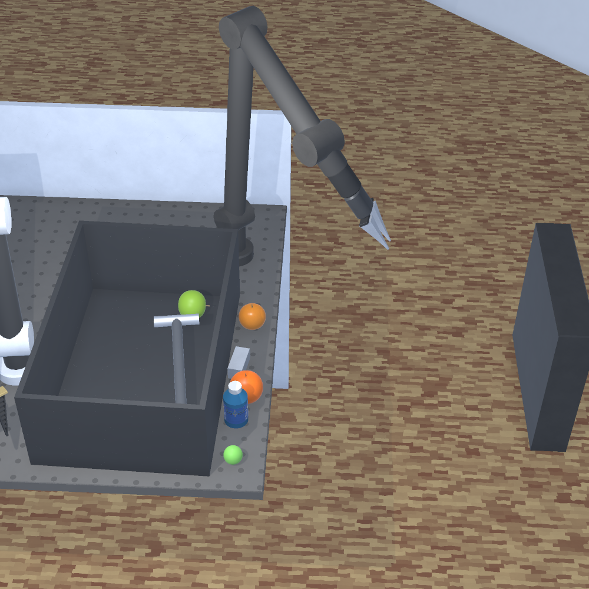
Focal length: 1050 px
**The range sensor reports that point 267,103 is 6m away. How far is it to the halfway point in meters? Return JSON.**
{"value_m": 3}

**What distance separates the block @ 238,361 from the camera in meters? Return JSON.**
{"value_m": 3.1}

